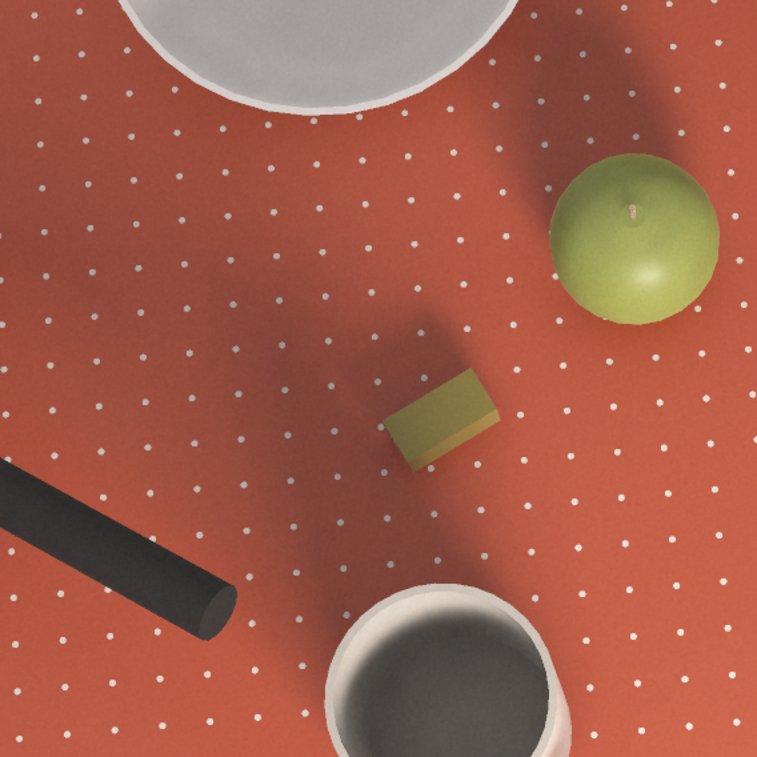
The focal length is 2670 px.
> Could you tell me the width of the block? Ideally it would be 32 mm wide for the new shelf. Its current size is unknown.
around 23 mm
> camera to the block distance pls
around 1044 mm
